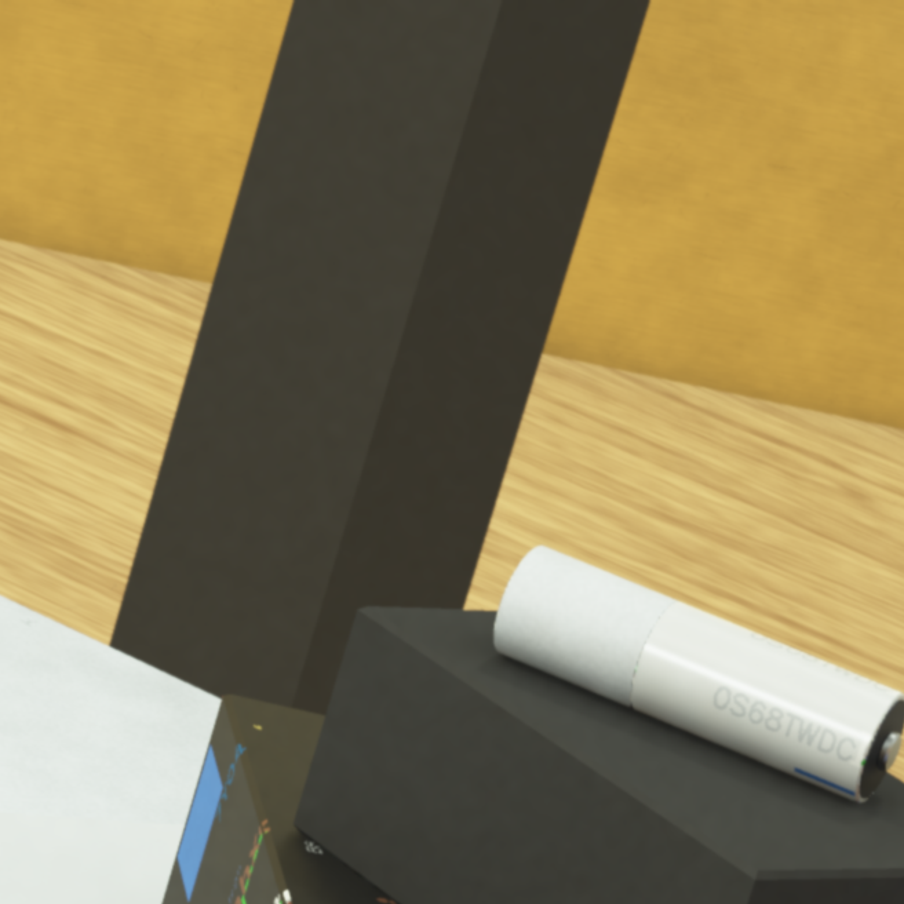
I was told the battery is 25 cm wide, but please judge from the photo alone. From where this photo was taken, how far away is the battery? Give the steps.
Physical size ~ 1.4 cm
Endpoints: (678, 726), (722, 620)
Size in the image = sqrt((722 - 678)**2 + (726 - 620)**2) = 115 px
Focal length ~ 4950 px
Distance from the camera = focal length * physical size / size in the image = 4950 * 1.4 / 115 = 60.3 cm
